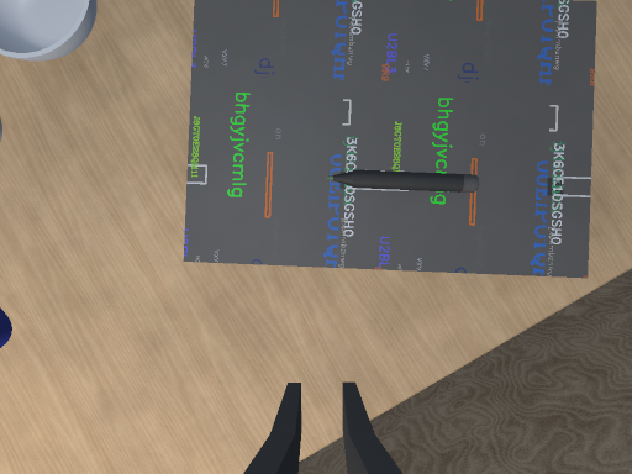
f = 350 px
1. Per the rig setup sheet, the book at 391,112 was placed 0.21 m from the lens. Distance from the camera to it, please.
Using the given value, 0.21 m.
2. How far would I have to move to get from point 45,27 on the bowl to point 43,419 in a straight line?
It comes to 0.269 m.
